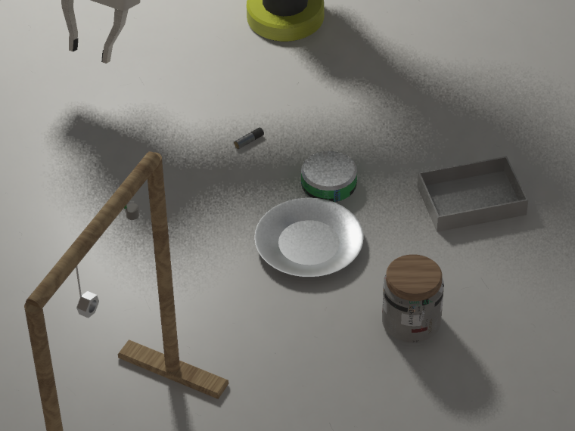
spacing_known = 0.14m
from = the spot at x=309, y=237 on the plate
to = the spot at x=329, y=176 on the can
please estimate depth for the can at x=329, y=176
3.49m
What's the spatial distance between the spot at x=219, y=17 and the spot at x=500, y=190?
0.81m
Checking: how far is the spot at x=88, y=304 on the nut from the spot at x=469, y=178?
1.08m
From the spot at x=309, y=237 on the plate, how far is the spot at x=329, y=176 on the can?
0.14m
